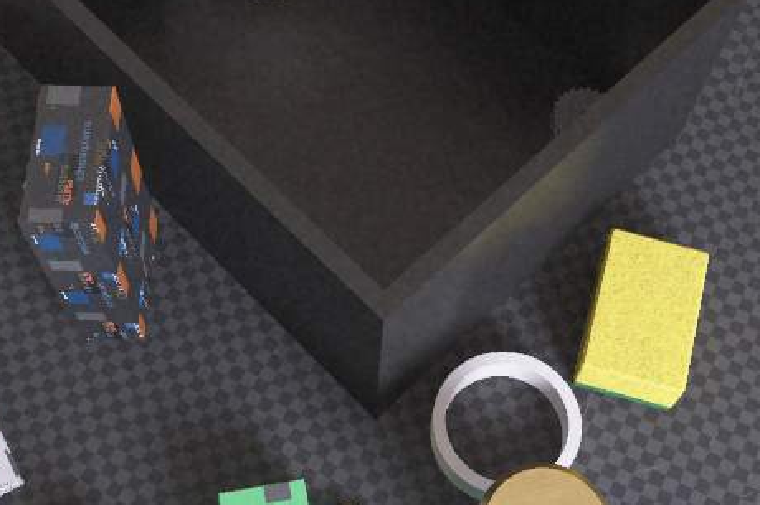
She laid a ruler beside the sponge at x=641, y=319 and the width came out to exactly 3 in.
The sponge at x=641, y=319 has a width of 3 in.
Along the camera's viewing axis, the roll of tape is 35 in out.
